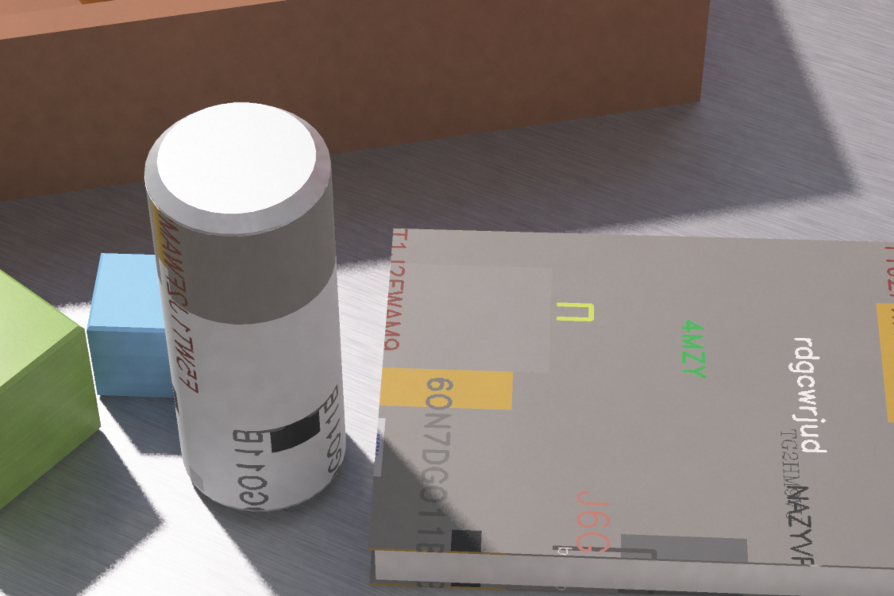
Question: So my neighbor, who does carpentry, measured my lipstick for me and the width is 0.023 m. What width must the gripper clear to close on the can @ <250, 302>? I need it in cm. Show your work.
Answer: Depth ≈ 71.6 cm
Endpoints: (164, 318), (338, 295)
Apparent span = sqrt((338 - 164)^2 + (318 - 295)^2) = 176 px
Focal length ≈ 2430 px
Actual span = depth * apparent span / focal length = 71.6 * 176 / 2430 = 5.2 cm
